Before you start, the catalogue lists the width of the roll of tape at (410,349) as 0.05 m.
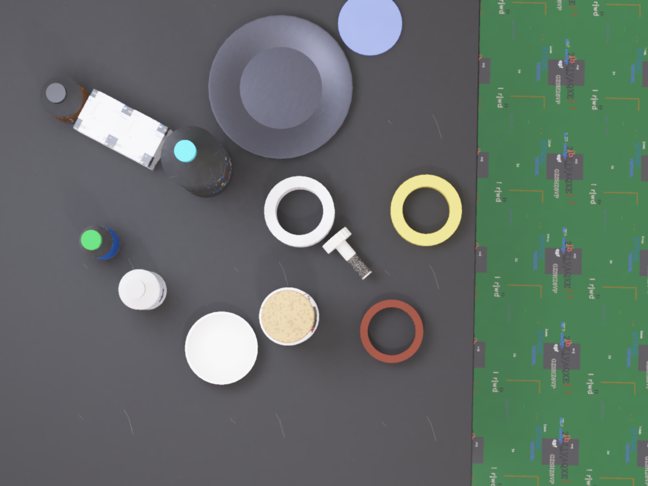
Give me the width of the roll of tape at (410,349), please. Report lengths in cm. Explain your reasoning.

Actual size = 5.0 cm (your figure)
So the width is 5.0 cm.
